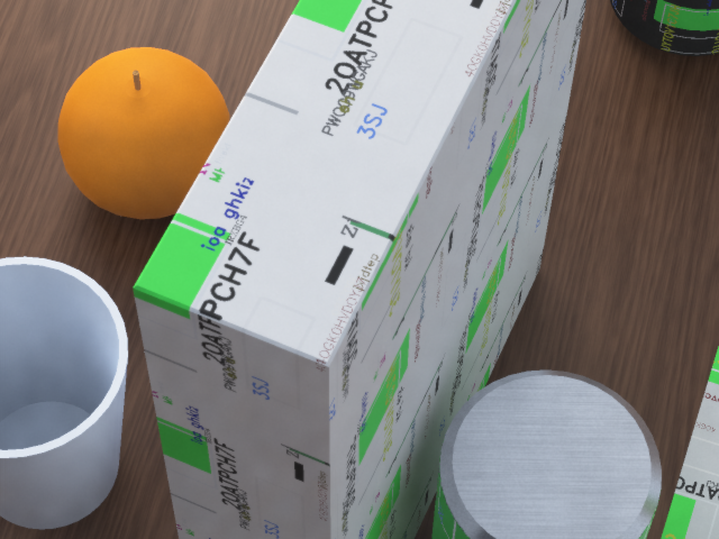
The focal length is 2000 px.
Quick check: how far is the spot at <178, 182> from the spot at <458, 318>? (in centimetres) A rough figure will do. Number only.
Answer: 18
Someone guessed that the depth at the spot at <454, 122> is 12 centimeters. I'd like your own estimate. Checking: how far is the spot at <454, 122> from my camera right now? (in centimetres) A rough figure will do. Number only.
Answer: 53
